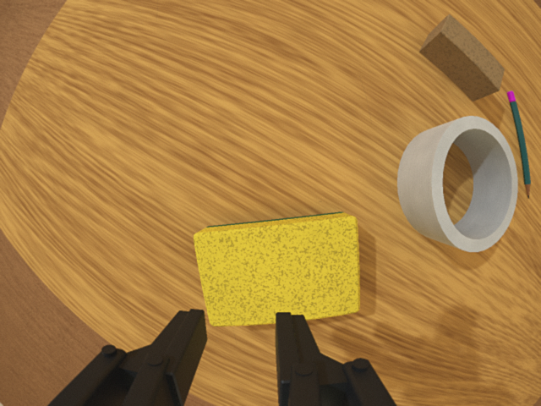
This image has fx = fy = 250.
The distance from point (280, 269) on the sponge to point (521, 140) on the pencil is 10.9 inches.
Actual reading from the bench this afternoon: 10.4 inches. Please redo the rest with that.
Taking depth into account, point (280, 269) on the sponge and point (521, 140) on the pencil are 10.4 inches apart.
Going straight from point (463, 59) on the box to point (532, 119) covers 5.7 inches.
